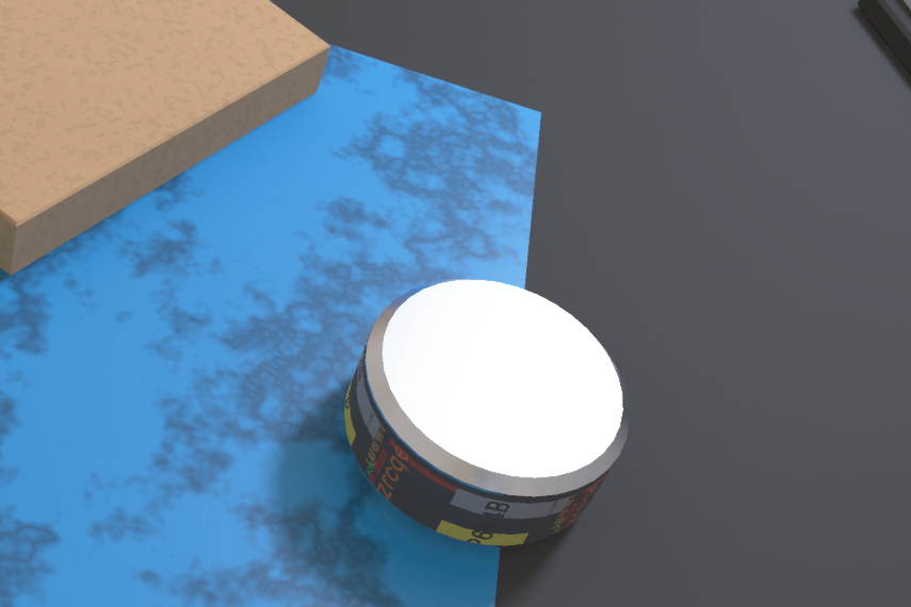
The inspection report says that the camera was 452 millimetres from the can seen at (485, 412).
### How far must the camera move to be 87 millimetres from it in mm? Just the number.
365

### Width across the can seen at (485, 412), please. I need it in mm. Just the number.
82

